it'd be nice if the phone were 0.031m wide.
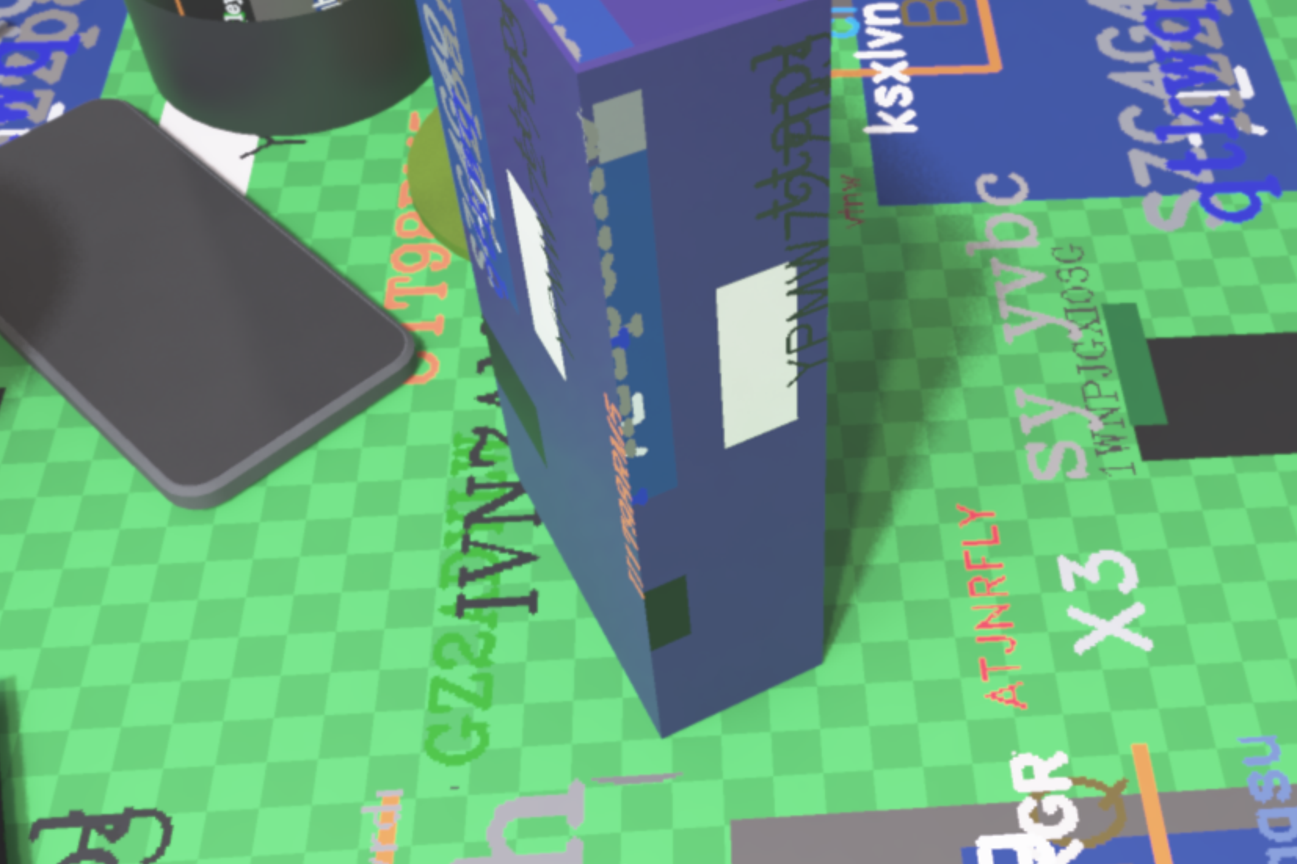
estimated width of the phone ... 0.073m
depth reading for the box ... 0.25m
